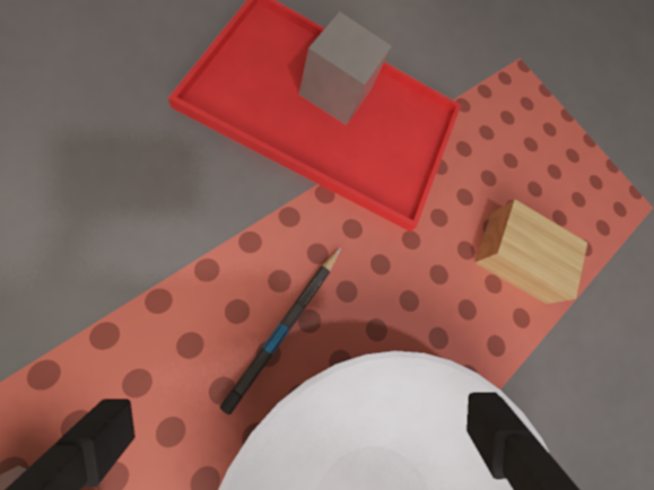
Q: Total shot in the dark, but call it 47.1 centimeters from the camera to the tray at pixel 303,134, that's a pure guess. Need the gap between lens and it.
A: 27.6 centimeters.
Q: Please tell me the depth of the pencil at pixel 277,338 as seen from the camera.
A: 22 centimeters.
